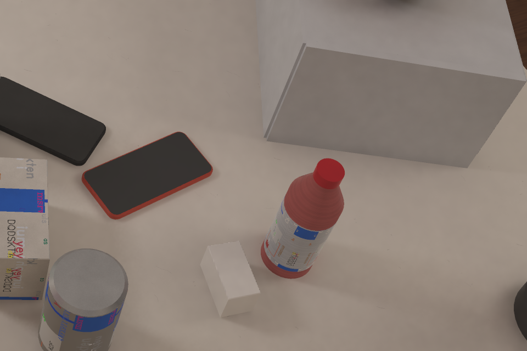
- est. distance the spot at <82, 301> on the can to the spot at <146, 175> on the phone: 0.26m.
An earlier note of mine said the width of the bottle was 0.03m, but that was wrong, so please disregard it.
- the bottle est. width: 0.06m.
